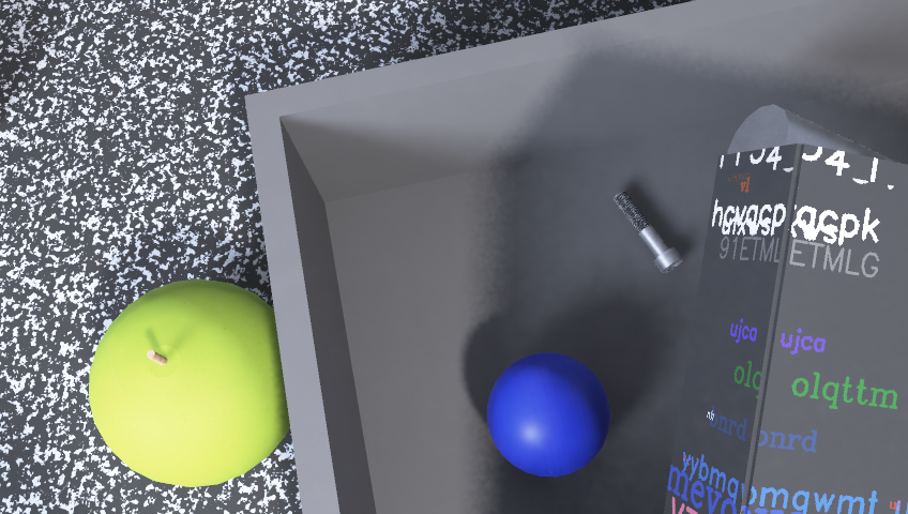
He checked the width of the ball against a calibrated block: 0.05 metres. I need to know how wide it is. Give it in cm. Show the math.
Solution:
Actual size = 5.0 cm, as given
Answer: 5.0 cm
